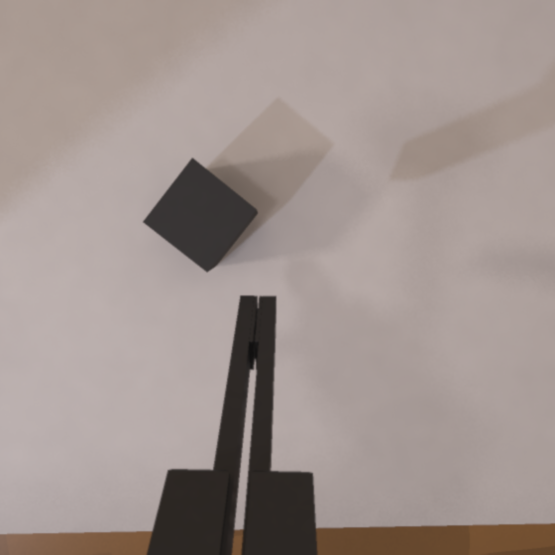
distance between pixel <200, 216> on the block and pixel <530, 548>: 29.2 centimeters
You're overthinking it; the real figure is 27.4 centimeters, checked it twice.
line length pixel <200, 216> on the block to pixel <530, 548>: 27.4 centimeters
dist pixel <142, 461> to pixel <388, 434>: 14.2 centimeters
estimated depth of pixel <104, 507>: 25.1 centimeters
